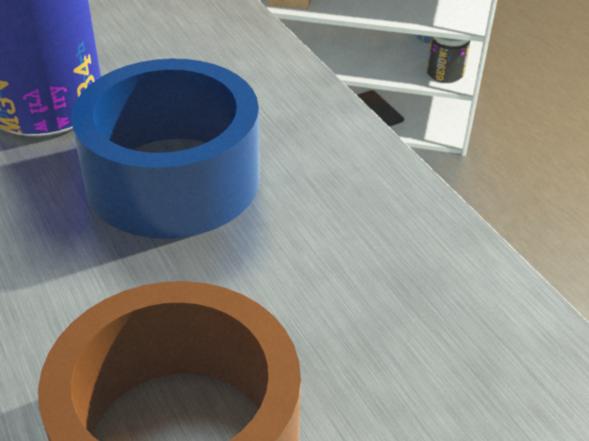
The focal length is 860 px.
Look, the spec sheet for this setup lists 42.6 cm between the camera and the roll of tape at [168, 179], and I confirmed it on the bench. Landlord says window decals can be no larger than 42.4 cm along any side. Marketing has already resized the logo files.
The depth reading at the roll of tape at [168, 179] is 42.6 cm.
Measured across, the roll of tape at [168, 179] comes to 9.4 cm.
